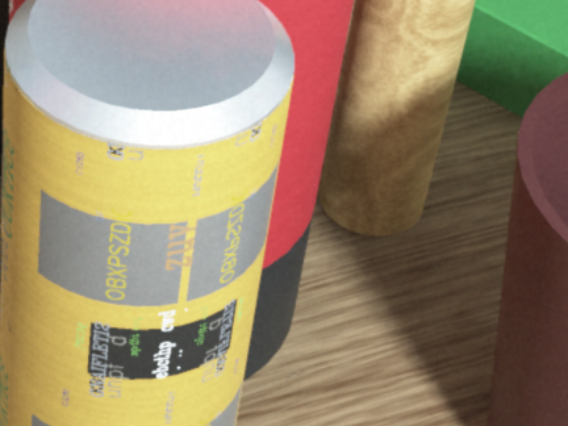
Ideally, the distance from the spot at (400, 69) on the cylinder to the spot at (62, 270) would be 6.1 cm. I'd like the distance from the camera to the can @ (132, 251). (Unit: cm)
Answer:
It's 31.5 cm away.
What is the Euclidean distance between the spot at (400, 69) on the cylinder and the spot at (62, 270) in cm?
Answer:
Just about 14.2 cm.
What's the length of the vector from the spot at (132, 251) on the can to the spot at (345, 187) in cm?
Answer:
~16 cm
